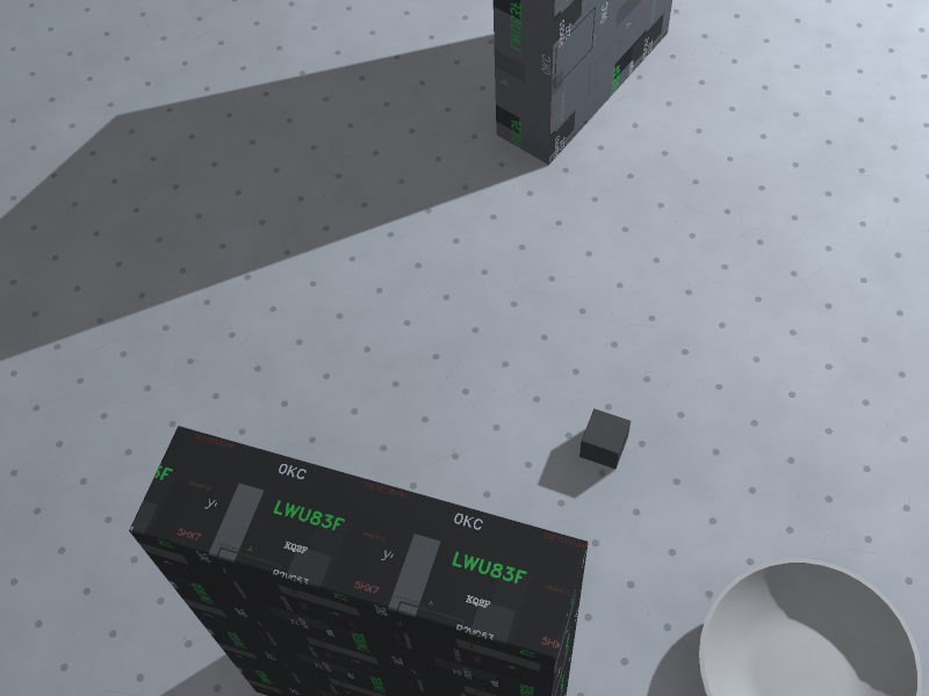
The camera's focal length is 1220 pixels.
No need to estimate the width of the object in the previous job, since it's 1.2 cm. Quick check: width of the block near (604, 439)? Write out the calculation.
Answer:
Distance from the camera ≈ 87.6 cm
Edge pixels: (585, 431), (624, 445)
Size in the image = sqrt((624 - 585)^2 + (445 - 431)^2) = 41 px
True size = distance from the camera * size in the image / focal length = 87.6 * 41 / 1220 = 2.9 cm
